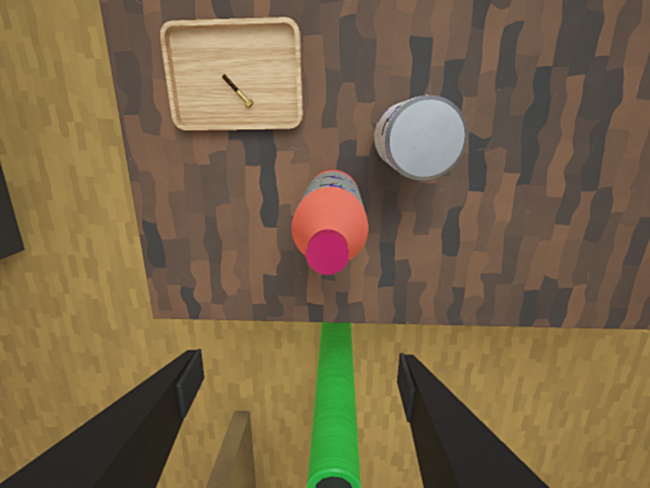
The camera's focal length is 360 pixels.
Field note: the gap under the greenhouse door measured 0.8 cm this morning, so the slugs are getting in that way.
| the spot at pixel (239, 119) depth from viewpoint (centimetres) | 42.1 |
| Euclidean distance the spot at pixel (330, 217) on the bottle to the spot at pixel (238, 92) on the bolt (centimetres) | 22.4 |
